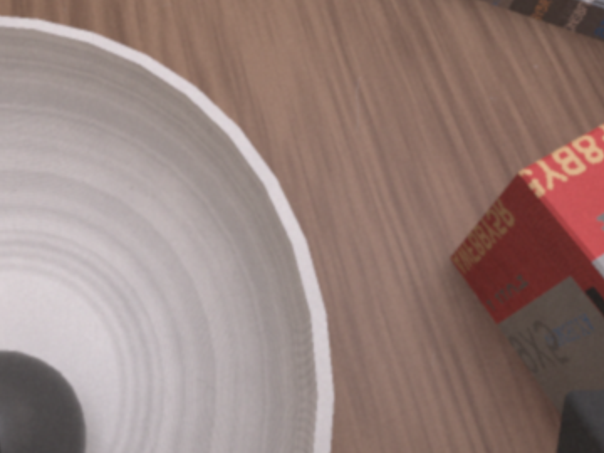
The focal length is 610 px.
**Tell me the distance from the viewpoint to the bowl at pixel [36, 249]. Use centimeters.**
17.8 cm

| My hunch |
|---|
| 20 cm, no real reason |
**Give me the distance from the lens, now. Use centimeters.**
17.8 cm

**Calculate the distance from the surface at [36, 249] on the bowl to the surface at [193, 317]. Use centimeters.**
5.4 cm

